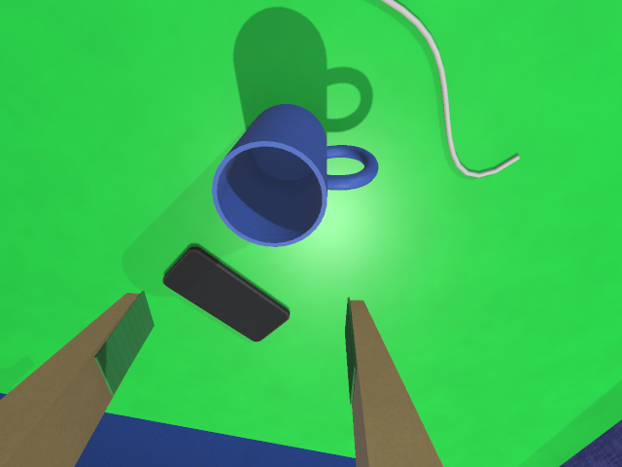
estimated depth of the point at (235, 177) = 0.247 metres
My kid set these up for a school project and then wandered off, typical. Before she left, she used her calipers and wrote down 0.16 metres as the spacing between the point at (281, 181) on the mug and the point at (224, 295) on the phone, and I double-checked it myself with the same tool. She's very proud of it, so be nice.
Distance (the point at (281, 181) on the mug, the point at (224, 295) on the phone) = 0.16 metres
